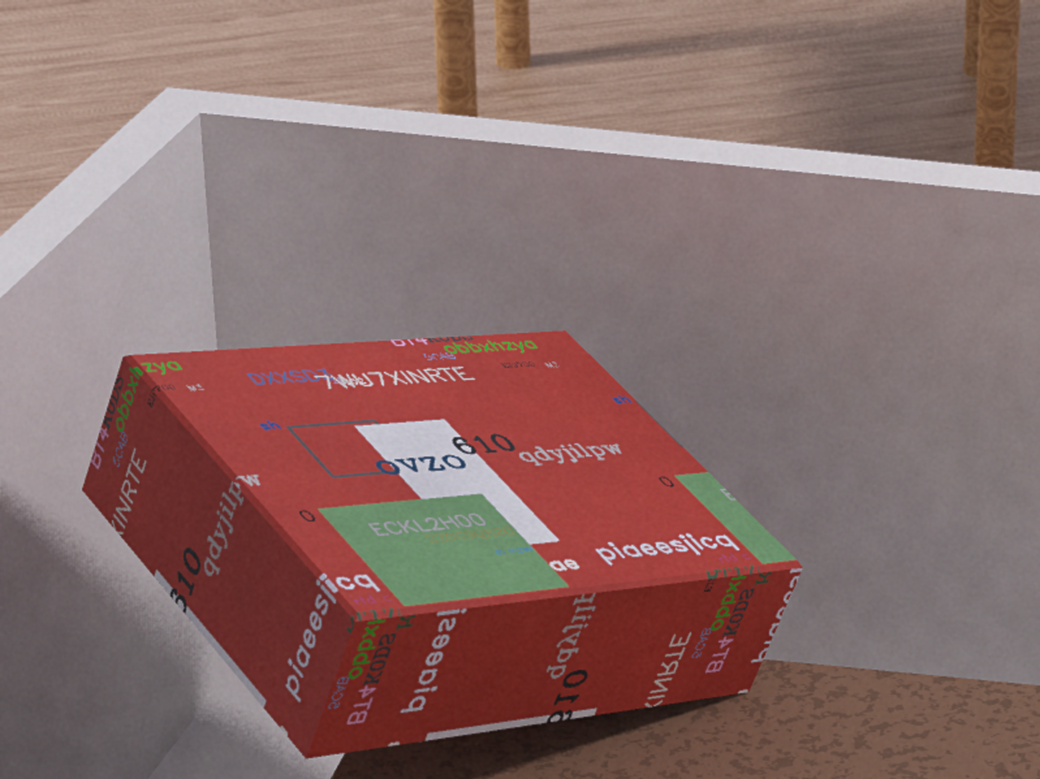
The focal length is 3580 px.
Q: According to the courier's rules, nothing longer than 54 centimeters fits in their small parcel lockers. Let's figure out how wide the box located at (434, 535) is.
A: Close to 10 centimeters.
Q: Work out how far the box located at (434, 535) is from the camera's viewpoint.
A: Approximately 56 centimeters.
